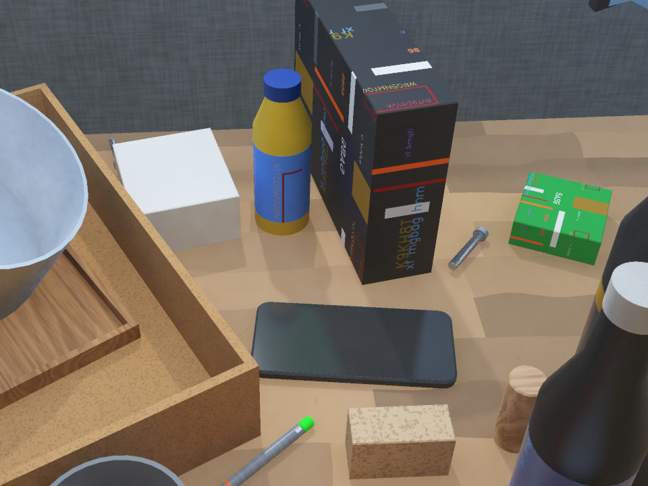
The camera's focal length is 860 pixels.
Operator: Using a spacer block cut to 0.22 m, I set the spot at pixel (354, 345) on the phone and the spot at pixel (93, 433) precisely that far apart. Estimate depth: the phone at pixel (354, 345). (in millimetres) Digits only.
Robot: 654
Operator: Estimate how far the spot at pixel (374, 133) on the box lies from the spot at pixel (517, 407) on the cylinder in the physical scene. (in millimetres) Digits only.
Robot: 209
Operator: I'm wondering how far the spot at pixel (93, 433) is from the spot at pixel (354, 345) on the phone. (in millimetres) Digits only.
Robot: 220
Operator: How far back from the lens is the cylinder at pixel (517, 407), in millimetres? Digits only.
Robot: 565
